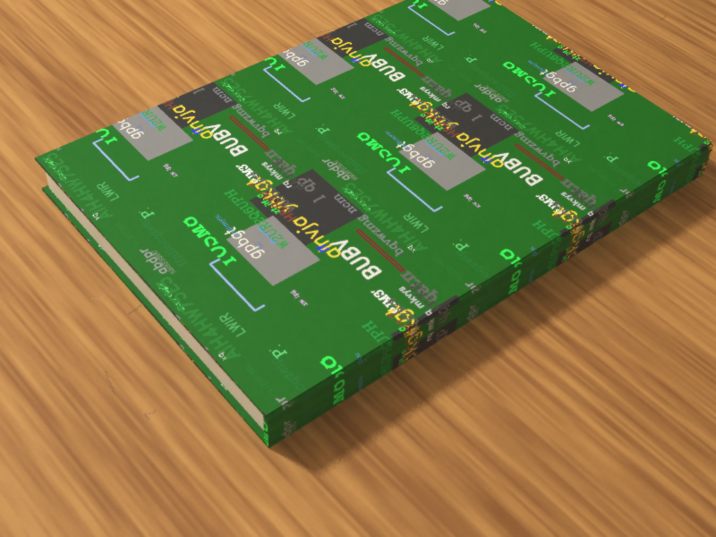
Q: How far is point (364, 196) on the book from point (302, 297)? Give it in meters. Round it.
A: Estimated: 0.05 m.
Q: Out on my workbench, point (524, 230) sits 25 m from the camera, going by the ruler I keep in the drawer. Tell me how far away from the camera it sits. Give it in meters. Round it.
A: That 25 m doesn't fit this picture. I'd estimate 0.33 m.
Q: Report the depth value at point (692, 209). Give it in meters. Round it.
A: Estimated at 0.36 m.
